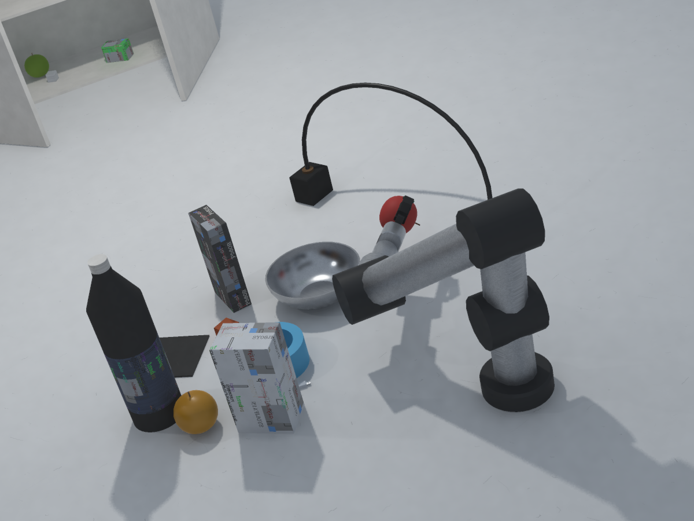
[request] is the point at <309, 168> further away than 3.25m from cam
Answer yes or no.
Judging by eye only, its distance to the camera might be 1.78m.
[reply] No
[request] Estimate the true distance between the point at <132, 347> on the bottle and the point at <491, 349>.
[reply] About 0.54m
